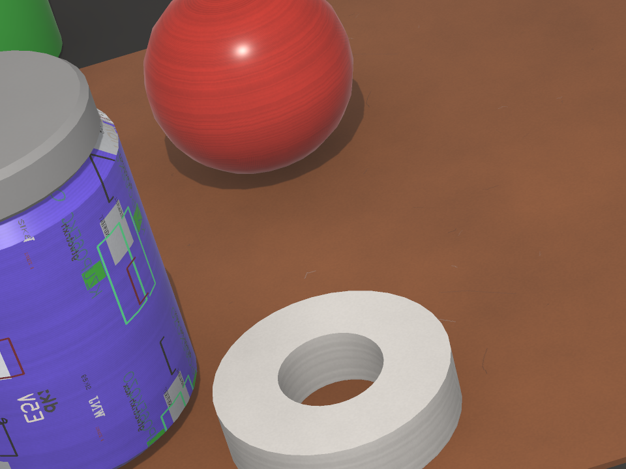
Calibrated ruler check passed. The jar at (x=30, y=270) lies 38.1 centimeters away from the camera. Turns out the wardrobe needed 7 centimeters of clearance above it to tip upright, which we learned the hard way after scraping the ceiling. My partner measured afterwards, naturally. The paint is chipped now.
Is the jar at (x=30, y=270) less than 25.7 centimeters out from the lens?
no
